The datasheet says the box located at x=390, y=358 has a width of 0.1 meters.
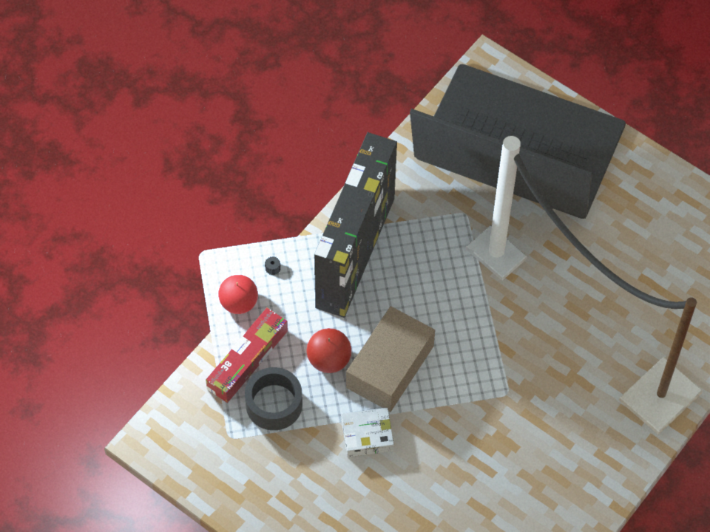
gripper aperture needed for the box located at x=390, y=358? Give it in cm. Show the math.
True size ≈ 10.0 cm (as stated)
There's nothing to calculate: the width is 10.0 cm.
